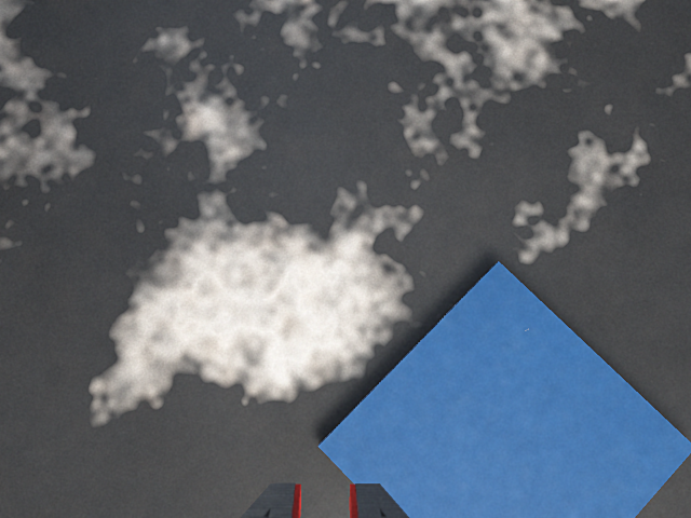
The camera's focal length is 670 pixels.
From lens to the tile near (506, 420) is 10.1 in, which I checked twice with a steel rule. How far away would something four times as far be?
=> 40.4 in.
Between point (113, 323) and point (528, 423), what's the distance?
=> 6.6 in.
